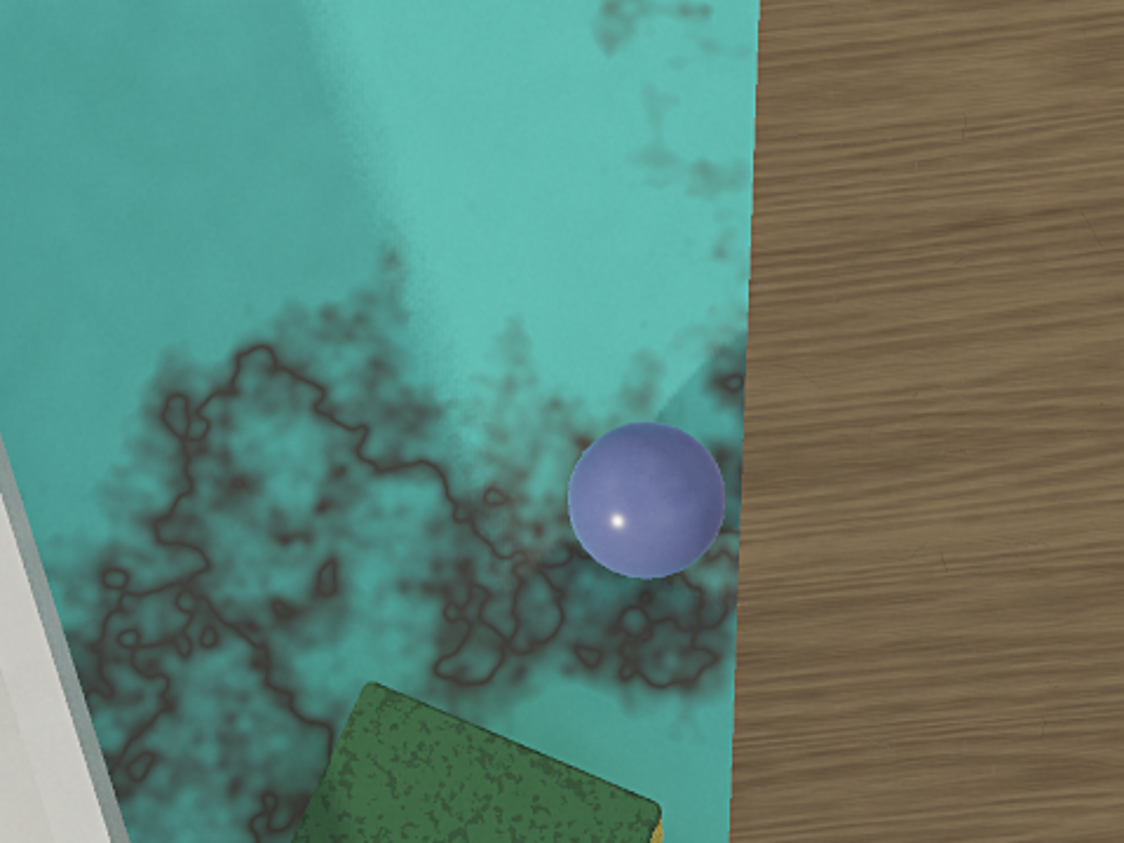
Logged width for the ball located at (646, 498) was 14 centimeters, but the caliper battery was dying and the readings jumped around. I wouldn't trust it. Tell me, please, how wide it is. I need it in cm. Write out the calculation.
Distance from the camera ~ 120.8 cm
Edges: (591, 445), (701, 555)
Size in pixels = sqrt((701 - 591)**2 + (555 - 445)**2) = 156 px
Focal length ~ 4490 px
True size = distance from the camera * size in pixels / focal length = 120.8 * 156 / 4490 = 4.2 cm
